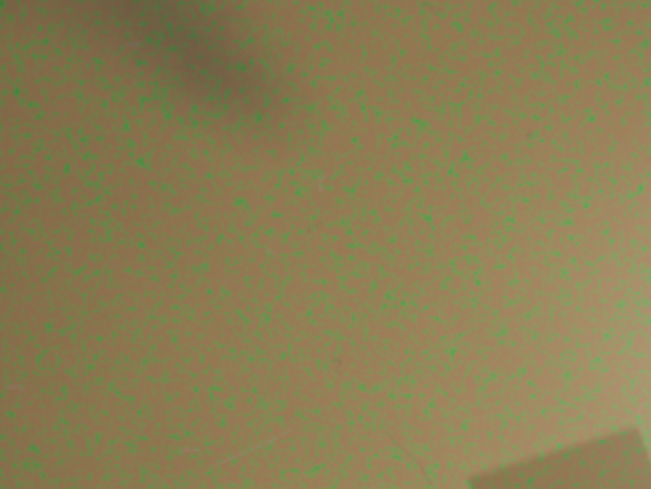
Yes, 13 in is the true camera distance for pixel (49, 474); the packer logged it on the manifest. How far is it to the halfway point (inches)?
It works out to 6.5 in.

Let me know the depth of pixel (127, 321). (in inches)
That's 12.2 in.

